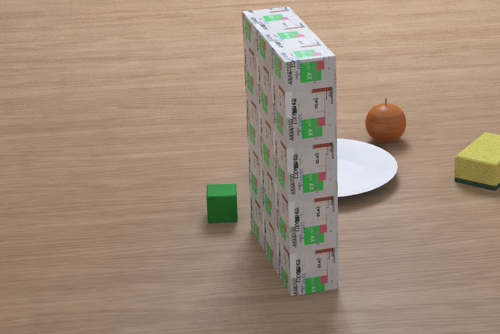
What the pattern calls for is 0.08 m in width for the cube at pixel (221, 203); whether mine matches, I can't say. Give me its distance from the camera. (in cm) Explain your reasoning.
True size ≈ 3.9 cm
Edges: (207, 204), (237, 202)
Apparent size = √((237 - 207)² + (204 - 202)²) = 30 px
Focal length ≈ 1410 px
Depth = focal length · true size / apparent size = 1410 · 3.9 / 30 = 183.3 cm
